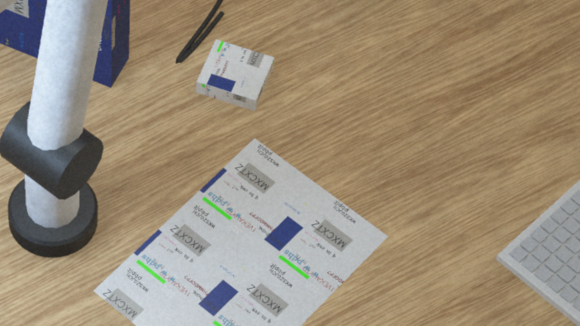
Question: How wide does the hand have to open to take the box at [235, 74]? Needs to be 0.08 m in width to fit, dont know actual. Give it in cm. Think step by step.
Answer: Depth ≈ 265.1 cm
Endpoints: (204, 65), (266, 84)
Size in the image = √((266 − 204)² + (84 − 65)²) = 65 px
Focal length ≈ 2100 px
True size = depth × size in the image / focal length = 265.1 × 65 / 2100 = 8.2 cm
